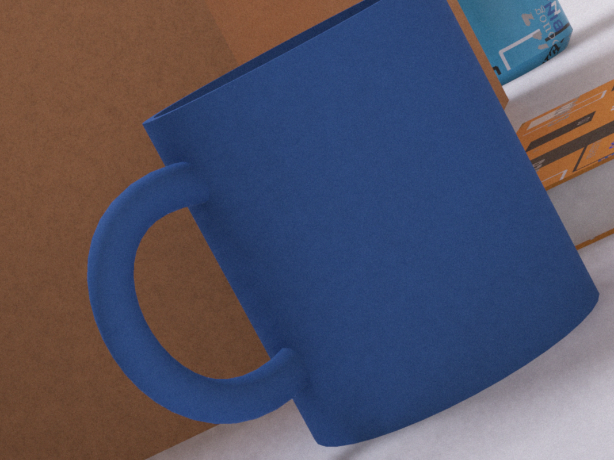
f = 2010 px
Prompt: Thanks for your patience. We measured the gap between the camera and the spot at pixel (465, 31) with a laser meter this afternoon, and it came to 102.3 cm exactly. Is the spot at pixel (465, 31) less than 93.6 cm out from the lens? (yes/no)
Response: No

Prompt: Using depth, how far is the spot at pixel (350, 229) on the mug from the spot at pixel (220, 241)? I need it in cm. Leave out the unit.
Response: 4

